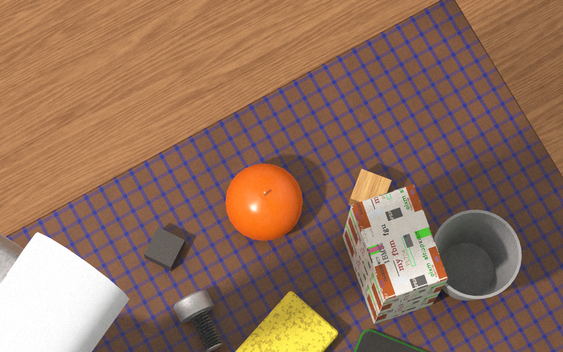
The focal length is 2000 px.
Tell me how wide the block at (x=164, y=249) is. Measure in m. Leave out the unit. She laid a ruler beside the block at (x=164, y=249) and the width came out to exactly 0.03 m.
0.03
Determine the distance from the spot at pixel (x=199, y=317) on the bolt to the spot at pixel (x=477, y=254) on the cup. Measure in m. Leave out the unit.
0.27
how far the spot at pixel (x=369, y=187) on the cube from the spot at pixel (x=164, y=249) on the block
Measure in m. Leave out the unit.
0.2
